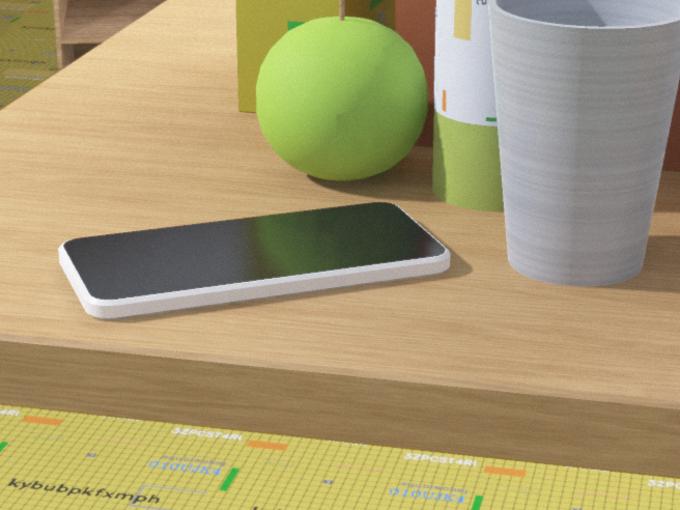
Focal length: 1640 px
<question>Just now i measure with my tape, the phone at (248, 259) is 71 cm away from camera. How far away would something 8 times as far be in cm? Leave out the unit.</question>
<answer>568</answer>
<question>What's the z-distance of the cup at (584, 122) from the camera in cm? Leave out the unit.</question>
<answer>66.9</answer>
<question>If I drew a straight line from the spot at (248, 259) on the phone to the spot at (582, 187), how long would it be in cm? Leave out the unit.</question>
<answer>14.6</answer>
